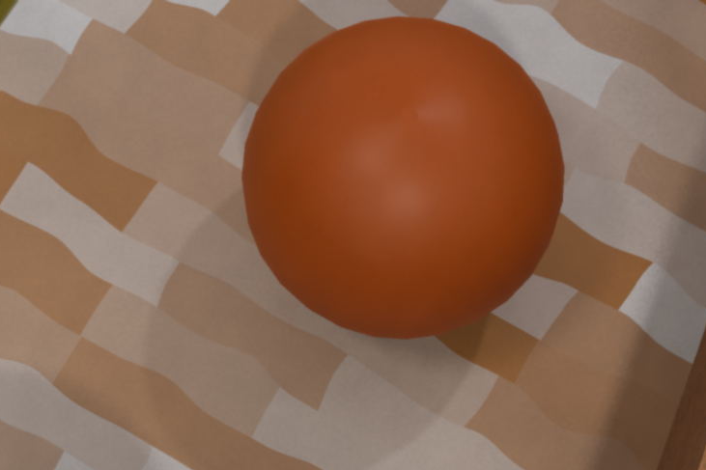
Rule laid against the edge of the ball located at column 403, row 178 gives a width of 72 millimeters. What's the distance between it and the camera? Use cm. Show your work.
Actual size = 7.2 cm (your figure)
Edge pixels: (244, 200), (561, 155)
Size in pixels = sqrt((561 - 244)^2 + (200 - 155)^2) = 320 px
Focal length ≈ 1820 px
Depth = focal length * actual size / size in pixels = 1820 * 7.2 / 320 = 41.0 cm
